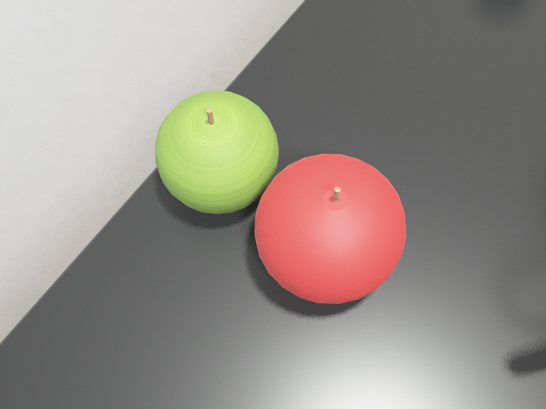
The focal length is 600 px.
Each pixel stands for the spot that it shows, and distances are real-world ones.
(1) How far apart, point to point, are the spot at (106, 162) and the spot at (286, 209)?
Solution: 779 mm
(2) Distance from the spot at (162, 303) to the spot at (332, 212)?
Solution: 105 mm
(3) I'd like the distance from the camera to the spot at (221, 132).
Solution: 272 mm
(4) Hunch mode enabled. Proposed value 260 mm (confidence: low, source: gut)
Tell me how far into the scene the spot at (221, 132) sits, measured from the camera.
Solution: 272 mm
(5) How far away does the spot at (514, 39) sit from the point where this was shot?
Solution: 362 mm
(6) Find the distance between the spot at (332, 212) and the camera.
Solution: 247 mm
